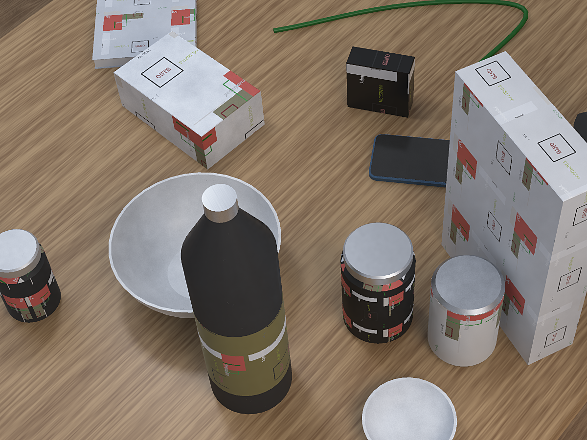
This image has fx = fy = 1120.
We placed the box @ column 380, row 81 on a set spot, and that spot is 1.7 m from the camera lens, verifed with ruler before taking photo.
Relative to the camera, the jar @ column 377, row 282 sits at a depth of 1.39 m.
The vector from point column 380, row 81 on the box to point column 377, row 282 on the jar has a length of 0.43 m.
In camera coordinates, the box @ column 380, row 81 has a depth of 1.7 m.
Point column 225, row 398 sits 1.44 m from the camera.
